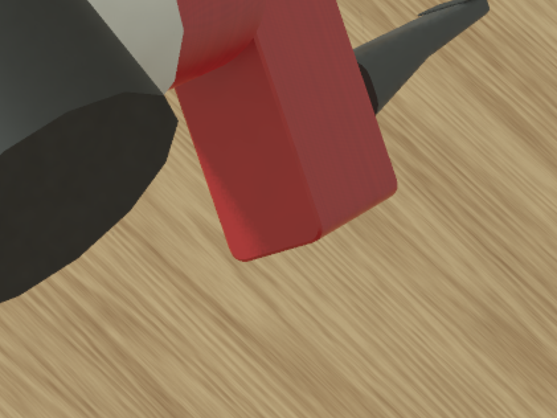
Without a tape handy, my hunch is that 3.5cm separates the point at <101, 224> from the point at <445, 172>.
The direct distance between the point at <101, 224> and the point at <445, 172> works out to 53.5cm.
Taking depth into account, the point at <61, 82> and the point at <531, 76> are 61.3cm apart.
